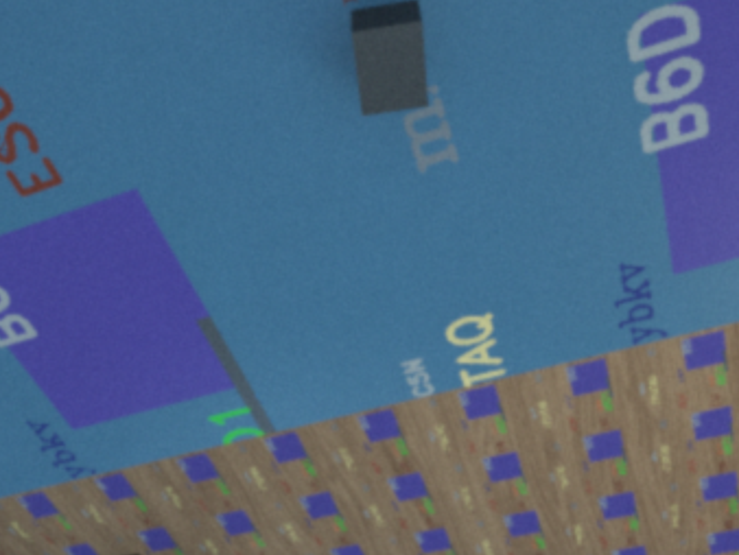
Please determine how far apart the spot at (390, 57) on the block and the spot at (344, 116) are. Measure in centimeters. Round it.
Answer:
About 4 cm
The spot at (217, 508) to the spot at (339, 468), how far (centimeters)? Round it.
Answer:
About 24 cm
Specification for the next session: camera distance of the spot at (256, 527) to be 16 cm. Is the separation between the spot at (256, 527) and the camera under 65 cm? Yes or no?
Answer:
No
